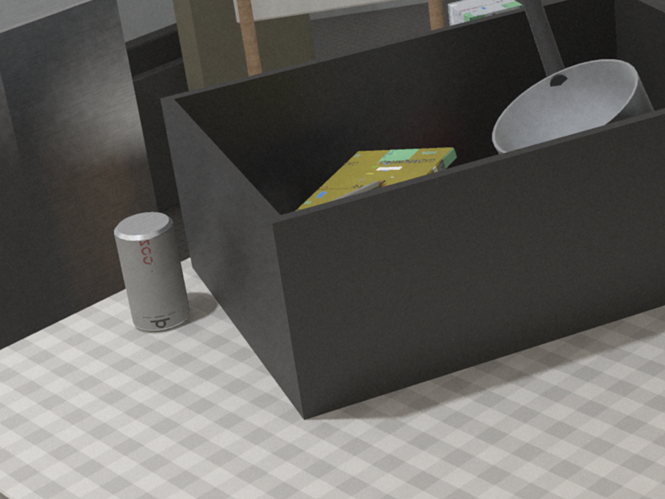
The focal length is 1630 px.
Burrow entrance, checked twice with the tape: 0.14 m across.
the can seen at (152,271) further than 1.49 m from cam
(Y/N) Y
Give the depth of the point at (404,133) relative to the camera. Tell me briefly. I'd estimate 2 m.
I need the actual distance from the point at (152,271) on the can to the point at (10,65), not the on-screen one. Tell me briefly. Around 1.25 m.
